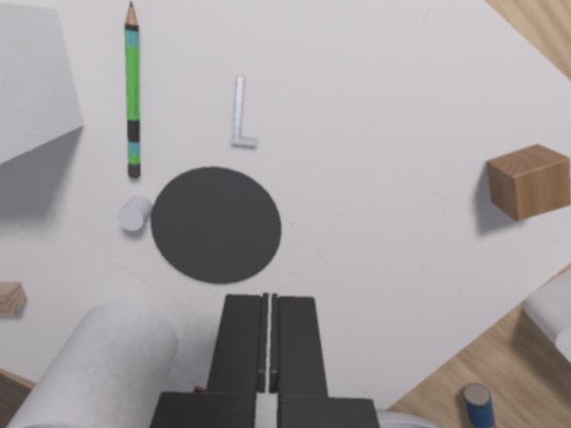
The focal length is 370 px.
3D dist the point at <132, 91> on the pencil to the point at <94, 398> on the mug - 17.7 cm.
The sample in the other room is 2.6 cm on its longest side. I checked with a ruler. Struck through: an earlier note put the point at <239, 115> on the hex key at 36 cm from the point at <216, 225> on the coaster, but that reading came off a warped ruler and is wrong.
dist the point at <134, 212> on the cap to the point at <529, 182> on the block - 22.9 cm.
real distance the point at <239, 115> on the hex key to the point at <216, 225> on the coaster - 7.5 cm.
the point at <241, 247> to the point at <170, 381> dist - 15.6 cm.
